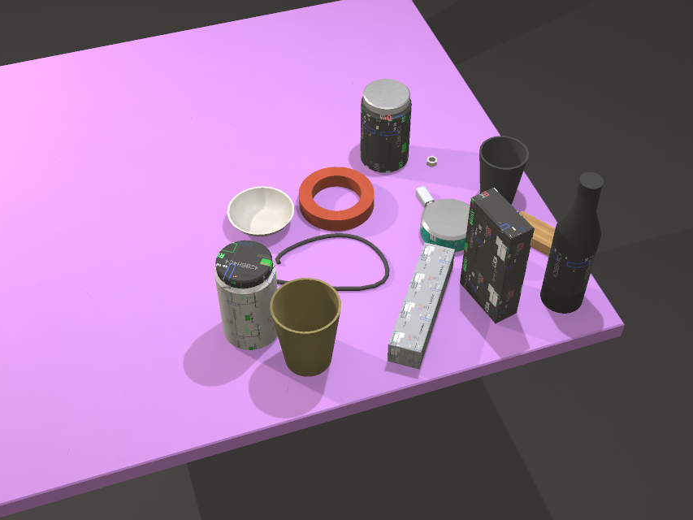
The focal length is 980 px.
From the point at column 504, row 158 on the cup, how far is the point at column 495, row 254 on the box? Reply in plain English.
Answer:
The vector from the point at column 504, row 158 on the cup to the point at column 495, row 254 on the box has a length of 27 centimetres.
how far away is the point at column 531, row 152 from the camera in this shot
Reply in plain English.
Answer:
The distance from the camera to the point at column 531, row 152 is 276 centimetres.
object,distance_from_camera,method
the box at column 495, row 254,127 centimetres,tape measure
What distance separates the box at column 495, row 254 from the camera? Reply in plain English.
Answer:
The distance between the lens and the box at column 495, row 254 is 127 centimetres.
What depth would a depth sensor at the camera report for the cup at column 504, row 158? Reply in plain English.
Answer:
The cup at column 504, row 158 has a depth from the camera of 148 centimetres.
